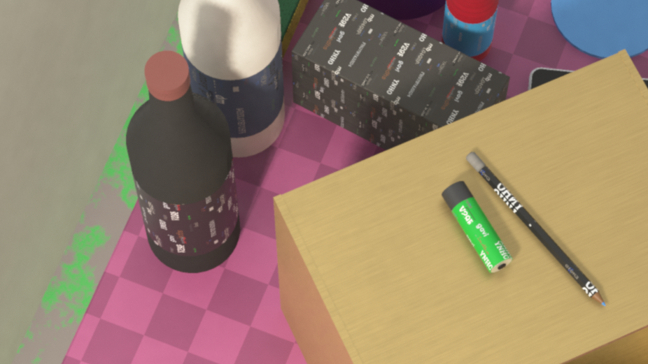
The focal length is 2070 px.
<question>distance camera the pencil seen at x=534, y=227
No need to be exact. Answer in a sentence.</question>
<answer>The pencil seen at x=534, y=227 is at a depth of 1.4 metres.</answer>
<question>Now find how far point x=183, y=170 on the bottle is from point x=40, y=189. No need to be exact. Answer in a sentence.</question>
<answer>The vector from point x=183, y=170 on the bottle to point x=40, y=189 has a length of 0.7 metres.</answer>
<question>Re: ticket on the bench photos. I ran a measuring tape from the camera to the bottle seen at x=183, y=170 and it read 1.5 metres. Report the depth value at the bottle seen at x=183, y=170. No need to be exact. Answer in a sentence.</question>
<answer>The range from the camera to the bottle seen at x=183, y=170 is 1.5 metres.</answer>
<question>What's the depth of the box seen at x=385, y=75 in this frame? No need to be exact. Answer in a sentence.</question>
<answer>The z-distance from the camera to the box seen at x=385, y=75 is 1.6 metres.</answer>
